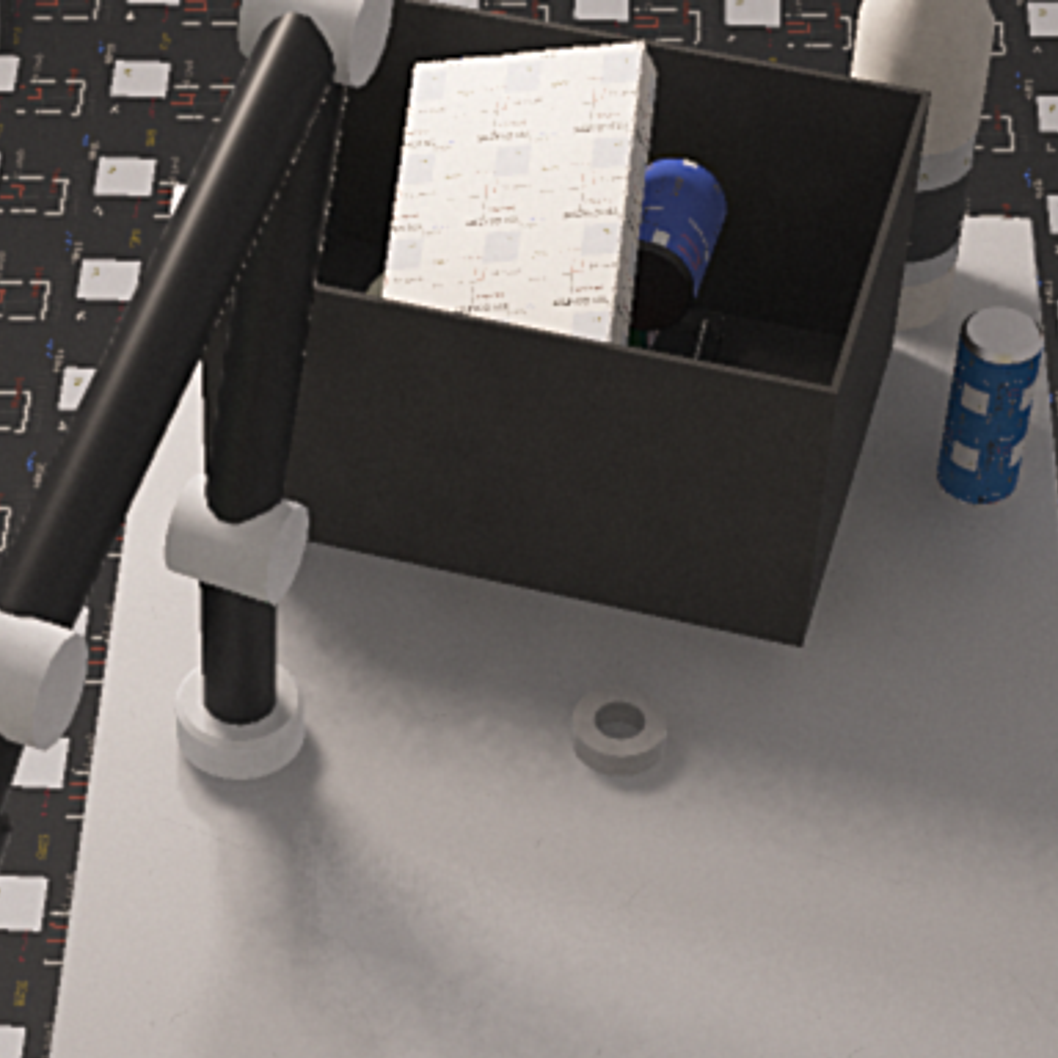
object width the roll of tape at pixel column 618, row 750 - 0.06 m
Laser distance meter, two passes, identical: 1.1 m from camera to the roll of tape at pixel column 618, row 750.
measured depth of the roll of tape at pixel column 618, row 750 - 1.1 m
